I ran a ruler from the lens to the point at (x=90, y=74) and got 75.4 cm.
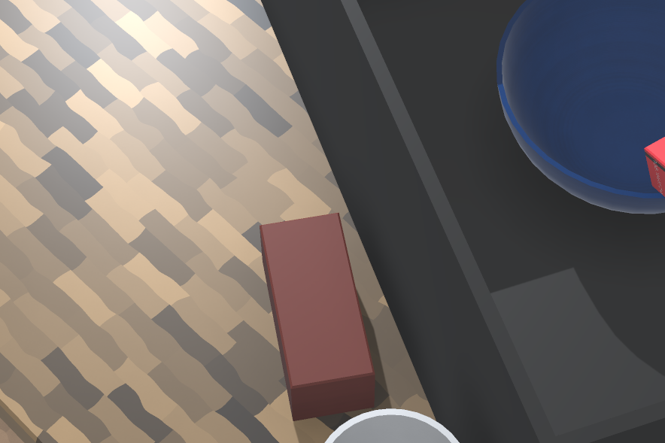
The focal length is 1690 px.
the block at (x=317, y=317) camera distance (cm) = 65.3
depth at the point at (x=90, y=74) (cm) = 75.4
